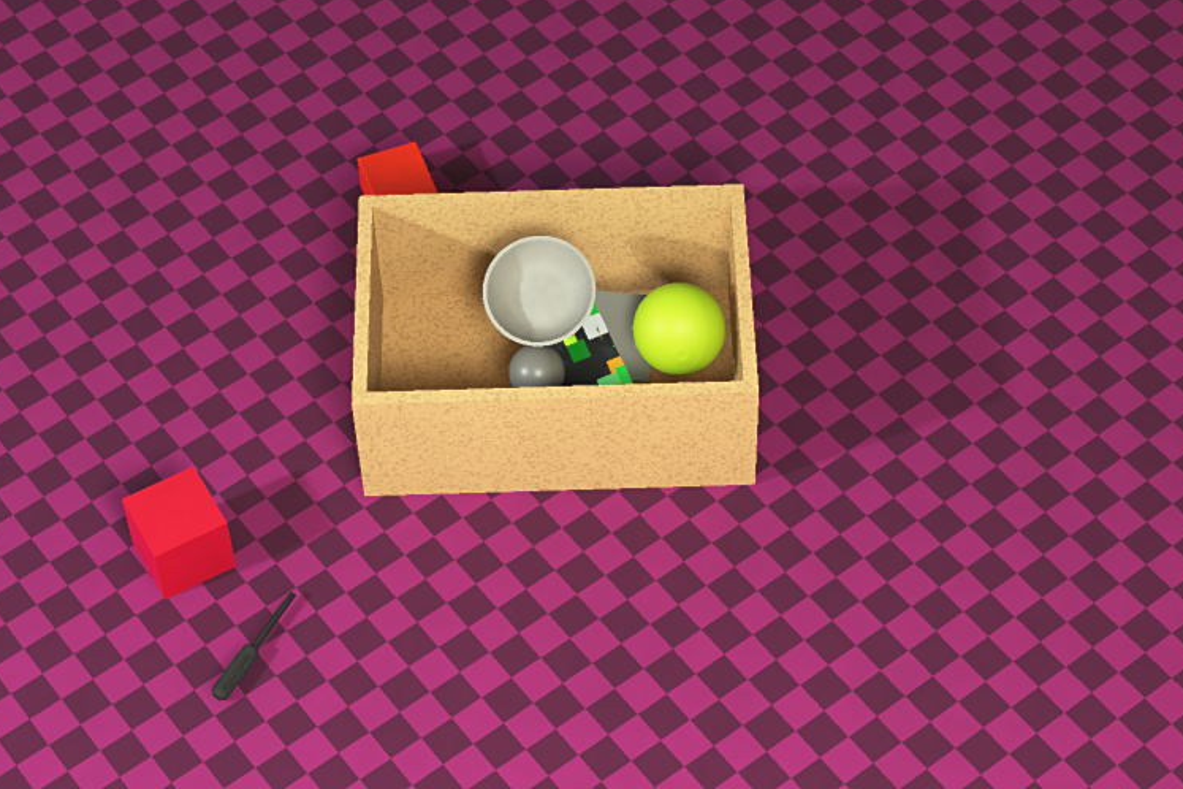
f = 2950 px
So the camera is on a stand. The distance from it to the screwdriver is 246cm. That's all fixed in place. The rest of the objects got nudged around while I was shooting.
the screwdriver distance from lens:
246cm
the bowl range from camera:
259cm
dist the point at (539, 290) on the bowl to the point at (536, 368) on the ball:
8cm
